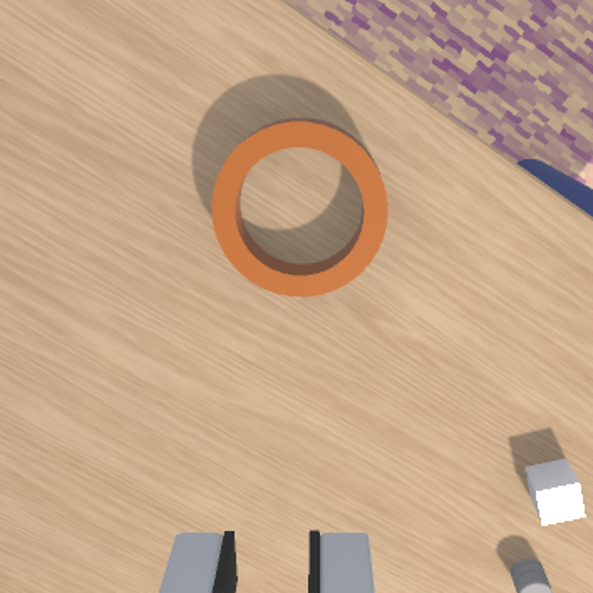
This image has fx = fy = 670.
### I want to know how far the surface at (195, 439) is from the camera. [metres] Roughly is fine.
~0.48 m

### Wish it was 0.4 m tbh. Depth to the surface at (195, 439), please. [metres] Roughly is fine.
~0.48 m

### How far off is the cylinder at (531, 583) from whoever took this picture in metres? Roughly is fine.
~0.48 m

